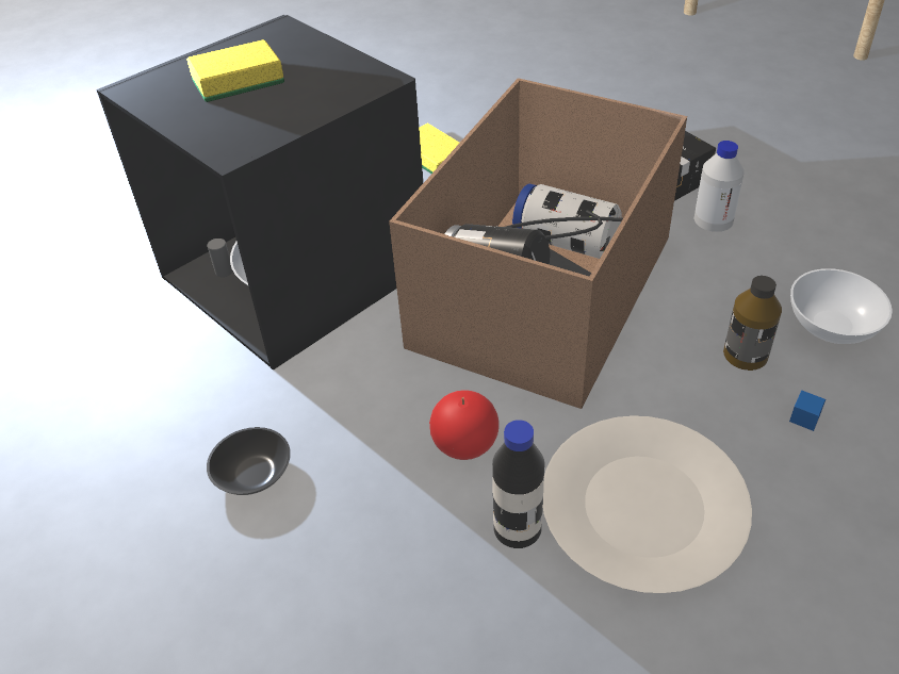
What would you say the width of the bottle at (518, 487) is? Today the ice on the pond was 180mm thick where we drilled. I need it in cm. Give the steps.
Depth ~ 92.8 cm
Edges: (493, 483), (543, 483)
Apparent size = 543 - 493 = 50 px
Focal length ~ 890 px
Physical size = depth * apparent size / focal length = 92.8 * 50 / 890 = 5.2 cm
